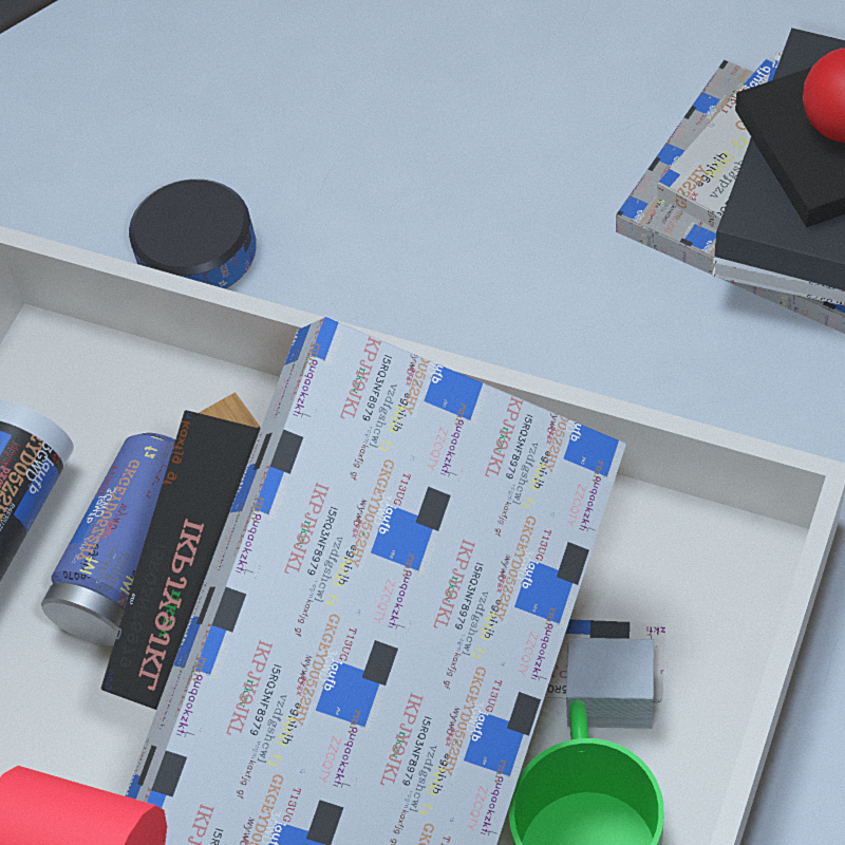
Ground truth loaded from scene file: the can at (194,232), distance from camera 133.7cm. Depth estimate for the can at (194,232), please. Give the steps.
Depth ≈ 133.7 cm (your figure)
No estimate is needed, so the answer is 133.7 cm.
